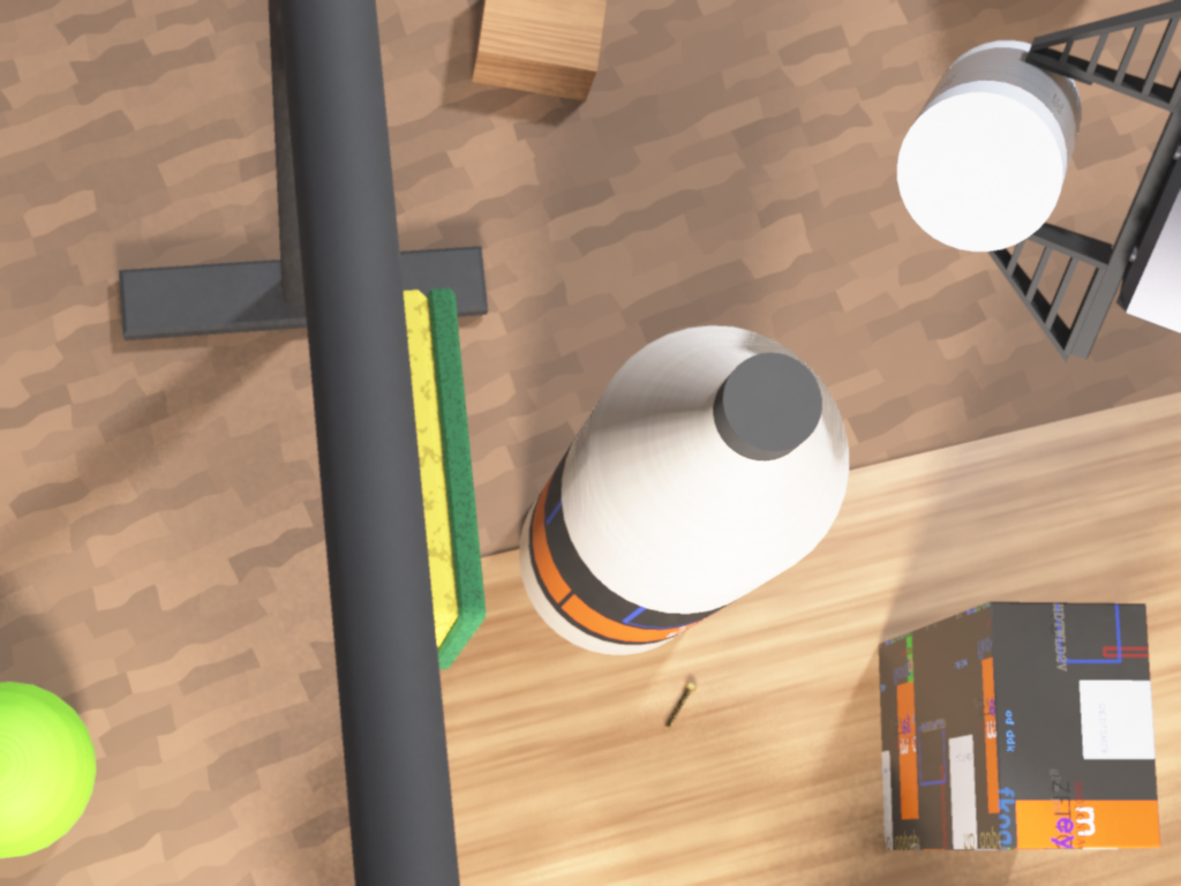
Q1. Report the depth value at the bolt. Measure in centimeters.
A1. 88.7 centimetres.

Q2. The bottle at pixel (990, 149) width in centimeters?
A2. 4.5 centimetres.

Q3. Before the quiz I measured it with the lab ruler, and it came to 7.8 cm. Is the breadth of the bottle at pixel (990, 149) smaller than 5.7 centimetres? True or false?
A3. False.

